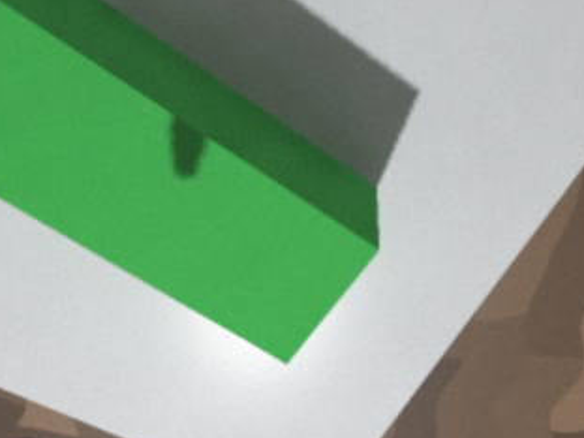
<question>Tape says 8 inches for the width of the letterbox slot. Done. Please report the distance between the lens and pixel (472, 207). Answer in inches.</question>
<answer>8 inches</answer>
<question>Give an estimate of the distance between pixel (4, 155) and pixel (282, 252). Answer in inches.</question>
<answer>3 inches</answer>
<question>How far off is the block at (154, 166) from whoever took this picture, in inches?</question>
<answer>6 inches</answer>
